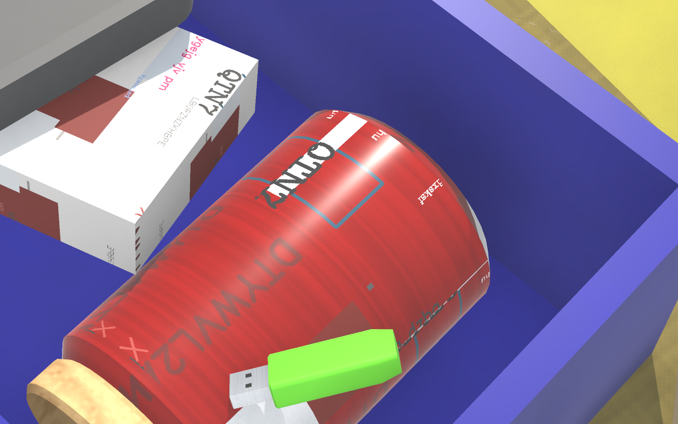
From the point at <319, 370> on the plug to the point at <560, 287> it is 0.13 meters.
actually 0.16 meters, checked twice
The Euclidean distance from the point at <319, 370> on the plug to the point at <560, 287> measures 0.16 meters.
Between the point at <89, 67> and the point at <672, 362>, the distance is 0.27 meters.
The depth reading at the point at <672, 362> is 0.66 meters.
